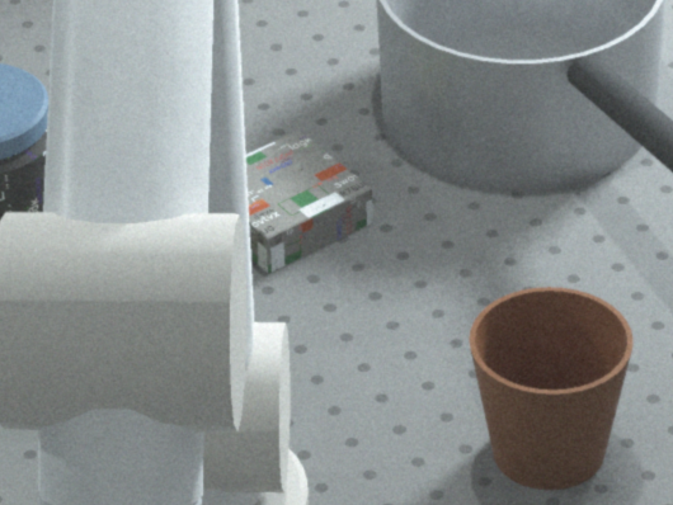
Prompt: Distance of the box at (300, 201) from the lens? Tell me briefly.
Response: Somewhere near 1.97 m.

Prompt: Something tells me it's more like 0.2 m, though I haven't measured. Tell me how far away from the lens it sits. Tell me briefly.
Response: It's about 1.97 m away.

